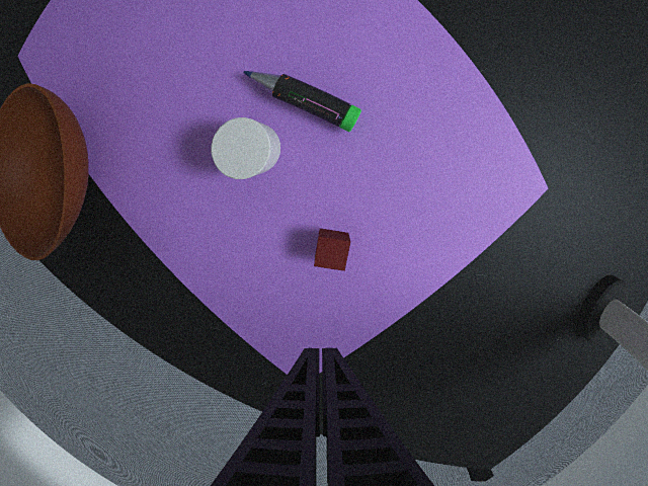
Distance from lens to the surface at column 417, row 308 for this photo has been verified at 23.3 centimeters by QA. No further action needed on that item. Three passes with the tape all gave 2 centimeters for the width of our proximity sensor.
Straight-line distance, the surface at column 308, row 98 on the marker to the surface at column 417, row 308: 18.4 centimeters.
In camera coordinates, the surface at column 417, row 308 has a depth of 23.3 centimeters.
